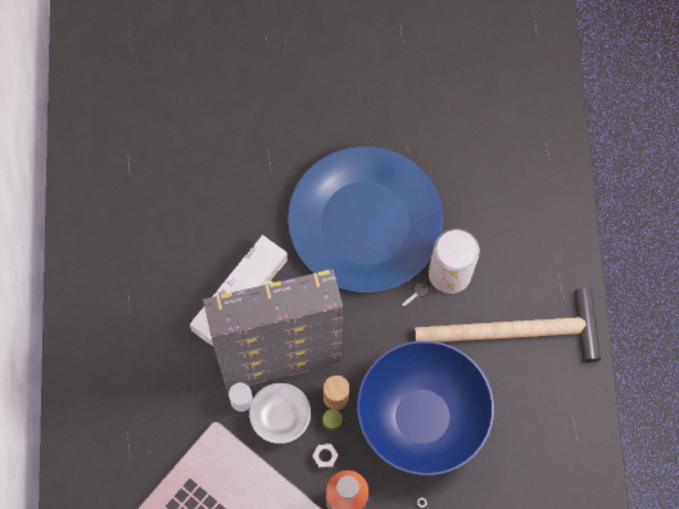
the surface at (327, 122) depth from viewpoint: 2.24 m.
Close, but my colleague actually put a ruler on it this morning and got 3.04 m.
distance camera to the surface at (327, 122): 3.04 m.
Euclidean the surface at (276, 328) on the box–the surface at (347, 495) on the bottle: 0.35 m.
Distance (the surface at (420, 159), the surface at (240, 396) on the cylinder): 0.65 m.
